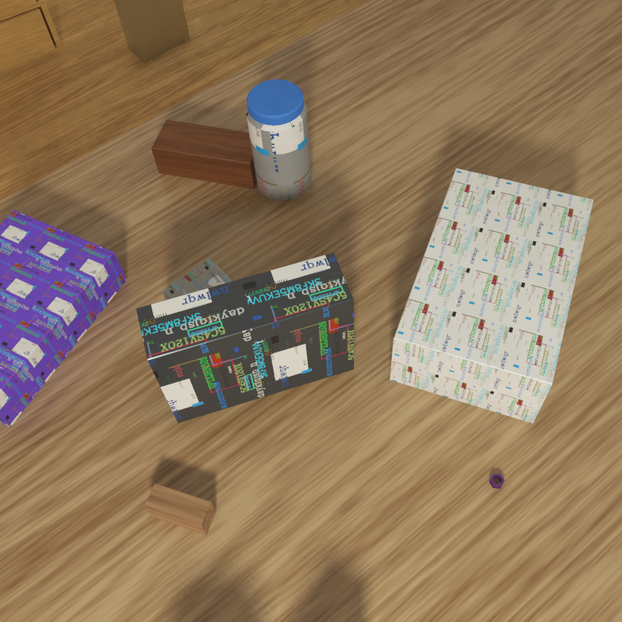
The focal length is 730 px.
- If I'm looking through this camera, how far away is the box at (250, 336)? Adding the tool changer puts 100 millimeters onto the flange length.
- Roughly 697 millimeters
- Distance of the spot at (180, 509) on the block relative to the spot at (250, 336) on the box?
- Roughly 182 millimeters
